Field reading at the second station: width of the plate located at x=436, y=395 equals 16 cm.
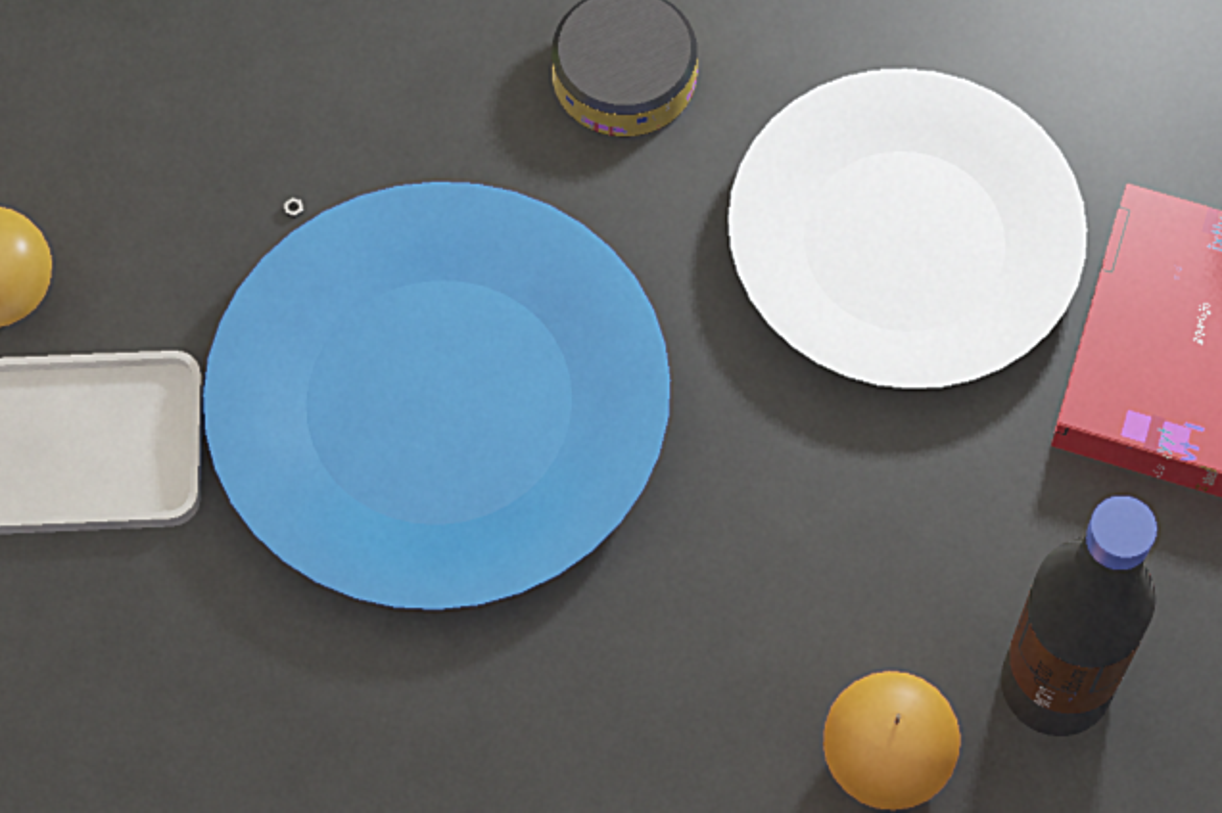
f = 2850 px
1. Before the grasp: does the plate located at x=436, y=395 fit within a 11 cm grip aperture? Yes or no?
No.
